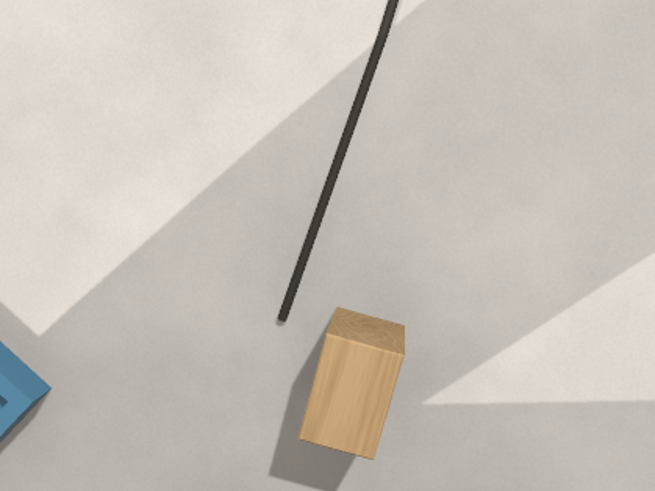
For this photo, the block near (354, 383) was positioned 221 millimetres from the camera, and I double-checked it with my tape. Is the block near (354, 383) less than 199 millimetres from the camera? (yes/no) No
